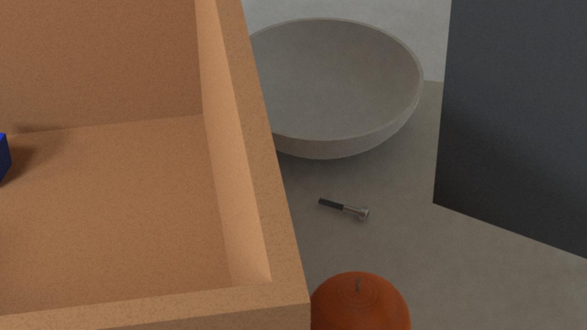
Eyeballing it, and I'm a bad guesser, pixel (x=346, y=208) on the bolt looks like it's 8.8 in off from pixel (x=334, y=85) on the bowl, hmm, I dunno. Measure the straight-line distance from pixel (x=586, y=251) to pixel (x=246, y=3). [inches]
About 67.4 in.
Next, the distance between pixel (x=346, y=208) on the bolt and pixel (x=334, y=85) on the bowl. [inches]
My estimate is 5.3 in.
